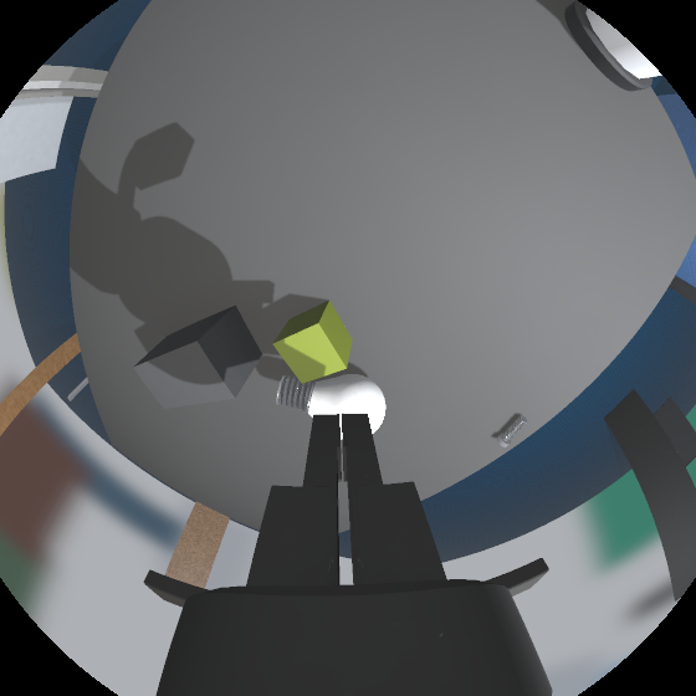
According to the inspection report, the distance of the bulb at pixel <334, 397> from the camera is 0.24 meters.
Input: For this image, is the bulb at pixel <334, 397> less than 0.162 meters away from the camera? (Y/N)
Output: N
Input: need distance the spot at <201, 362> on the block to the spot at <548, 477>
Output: 3.82 meters
